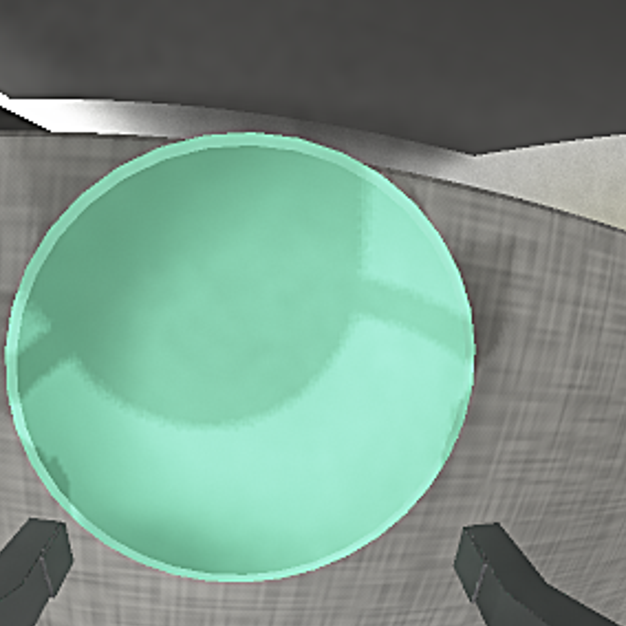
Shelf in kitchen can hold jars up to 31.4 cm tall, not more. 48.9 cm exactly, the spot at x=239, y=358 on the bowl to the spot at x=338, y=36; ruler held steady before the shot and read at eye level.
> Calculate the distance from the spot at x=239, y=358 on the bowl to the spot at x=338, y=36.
48.9 cm
